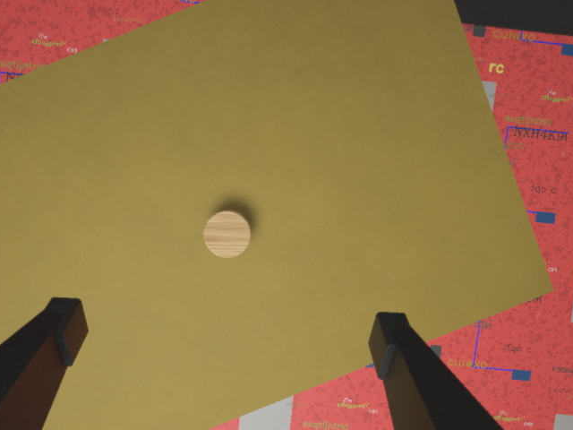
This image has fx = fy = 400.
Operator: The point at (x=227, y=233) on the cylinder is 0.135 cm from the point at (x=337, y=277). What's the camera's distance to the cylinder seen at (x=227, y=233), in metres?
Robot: About 0.422 m
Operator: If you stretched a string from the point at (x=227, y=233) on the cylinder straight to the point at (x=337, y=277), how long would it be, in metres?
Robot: Roughly 0.135 m. The 0.135 cm figure must have the wrong number or unit.
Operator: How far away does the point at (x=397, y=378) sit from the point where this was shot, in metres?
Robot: About 0.131 m
